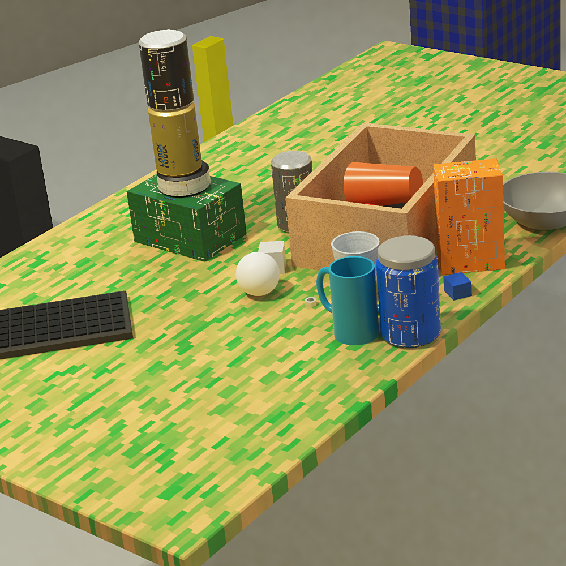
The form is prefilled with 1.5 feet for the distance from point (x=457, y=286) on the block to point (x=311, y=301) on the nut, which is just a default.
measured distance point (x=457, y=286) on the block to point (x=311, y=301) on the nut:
0.7 feet
